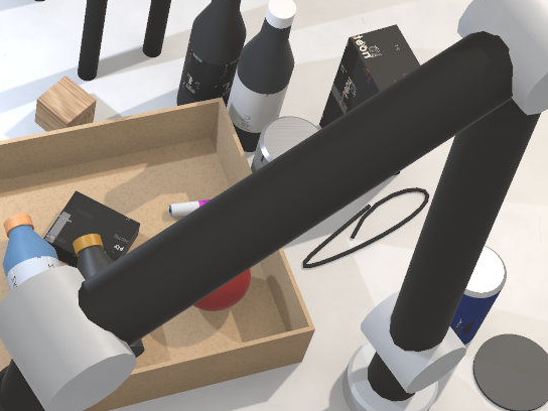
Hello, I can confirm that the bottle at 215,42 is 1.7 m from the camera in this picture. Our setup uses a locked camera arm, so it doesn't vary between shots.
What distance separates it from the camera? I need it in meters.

1.7

